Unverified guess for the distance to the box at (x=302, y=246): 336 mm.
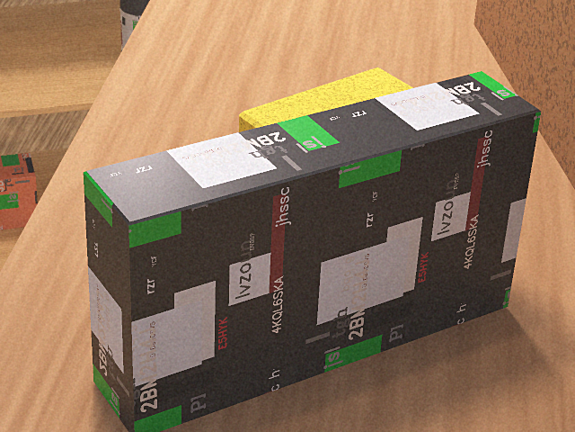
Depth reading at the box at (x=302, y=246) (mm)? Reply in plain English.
The camera is separated from the box at (x=302, y=246) by 458 mm.
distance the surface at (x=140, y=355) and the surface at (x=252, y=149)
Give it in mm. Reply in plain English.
Between the surface at (x=140, y=355) and the surface at (x=252, y=149), the distance is 81 mm.
